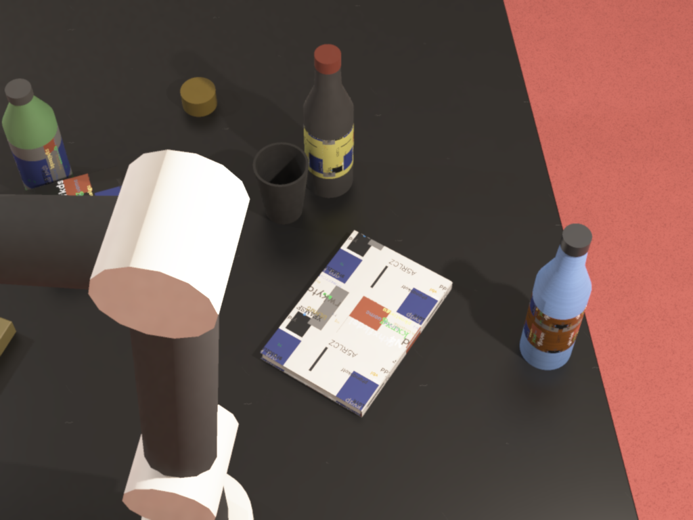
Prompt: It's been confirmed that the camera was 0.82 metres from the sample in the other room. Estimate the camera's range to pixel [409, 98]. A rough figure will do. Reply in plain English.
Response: In camera coordinates, pixel [409, 98] has a depth of 1.6 metres.

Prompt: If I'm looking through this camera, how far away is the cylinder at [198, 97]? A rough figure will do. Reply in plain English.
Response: The distance from the camera to the cylinder at [198, 97] is 1.6 metres.

